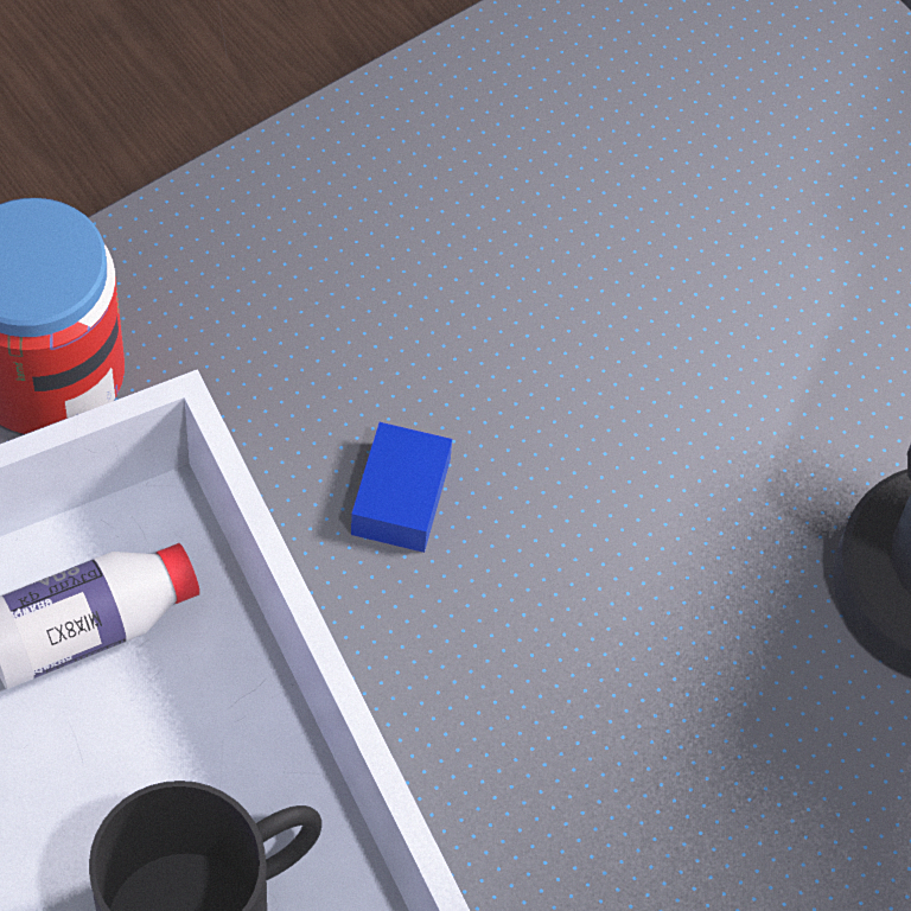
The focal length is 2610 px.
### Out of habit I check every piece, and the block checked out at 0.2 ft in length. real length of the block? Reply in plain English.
Along its longest axis, the block measures 0.2 ft.

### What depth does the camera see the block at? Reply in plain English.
The block has a depth from the camera of 4.4 ft.

